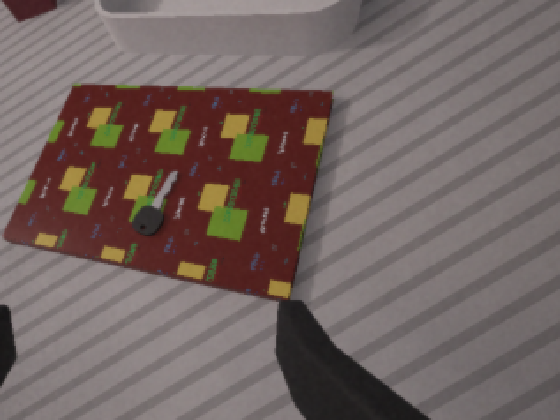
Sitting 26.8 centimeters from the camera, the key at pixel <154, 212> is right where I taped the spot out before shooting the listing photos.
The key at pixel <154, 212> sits 26.8 centimeters from the camera.
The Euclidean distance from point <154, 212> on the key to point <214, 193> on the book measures 4 centimeters.
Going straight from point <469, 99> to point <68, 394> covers 29.5 centimeters.
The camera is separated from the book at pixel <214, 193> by 27.4 centimeters.
